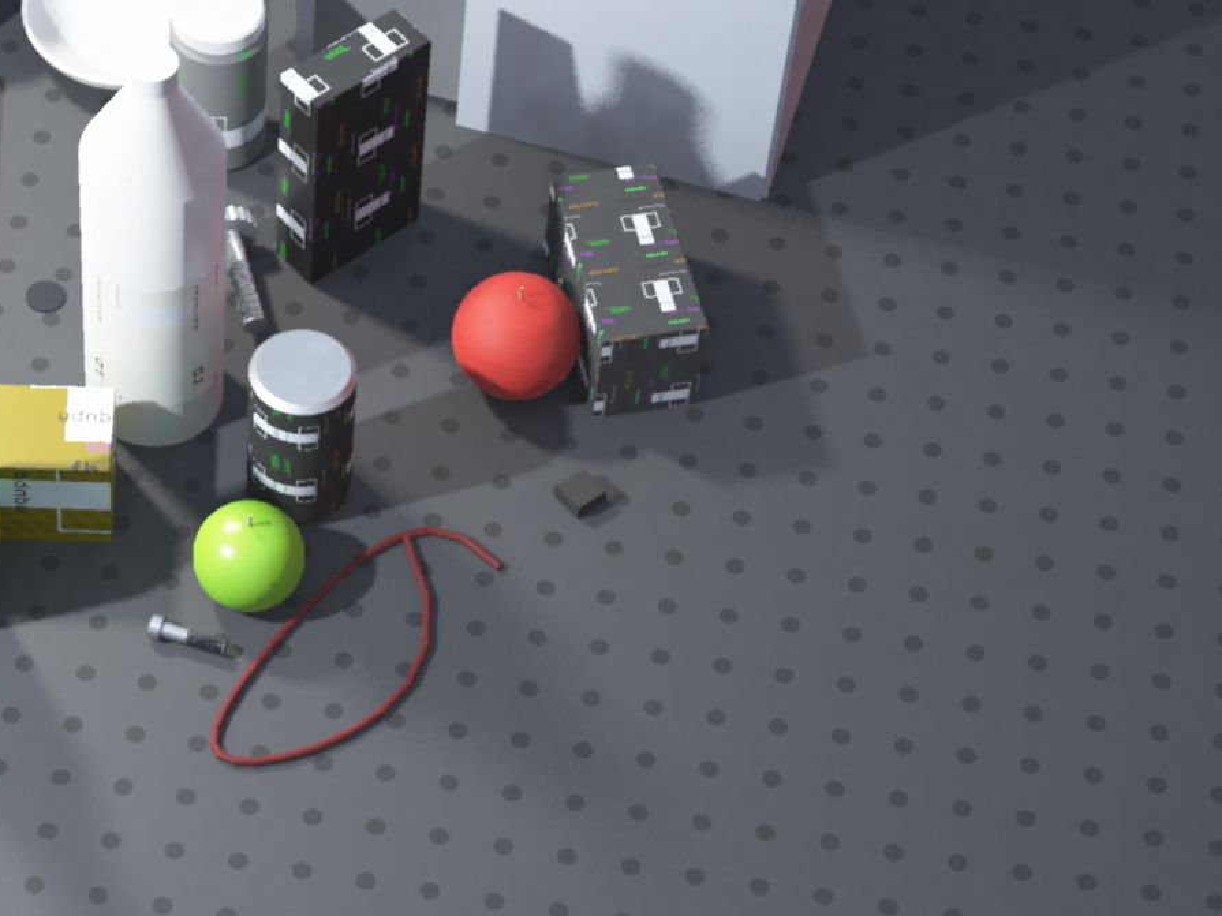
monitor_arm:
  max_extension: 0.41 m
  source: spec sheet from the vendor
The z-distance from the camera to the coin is 2.6 m.
